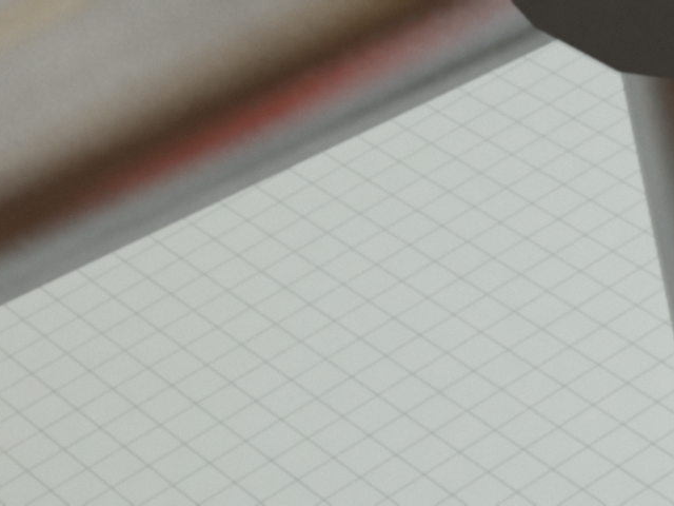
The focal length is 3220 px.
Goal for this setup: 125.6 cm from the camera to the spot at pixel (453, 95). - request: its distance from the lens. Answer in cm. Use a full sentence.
Along the camera's viewing axis, the spot at pixel (453, 95) is 134.7 centimeters out.
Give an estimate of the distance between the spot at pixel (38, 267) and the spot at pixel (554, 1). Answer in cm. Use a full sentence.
Measured in 3D, the distance from the spot at pixel (38, 267) to the spot at pixel (554, 1) is 16 centimeters.
